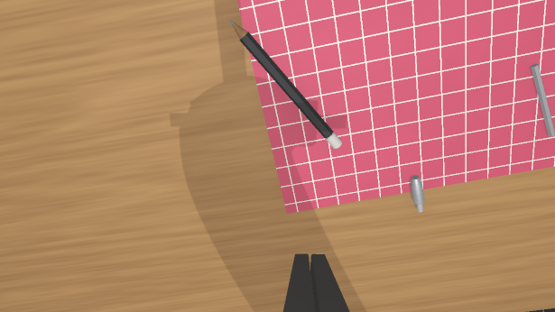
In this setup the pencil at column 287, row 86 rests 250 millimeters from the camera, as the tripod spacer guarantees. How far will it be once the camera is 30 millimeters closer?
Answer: 220 millimeters
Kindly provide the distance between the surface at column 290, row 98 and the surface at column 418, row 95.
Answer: 87 millimeters
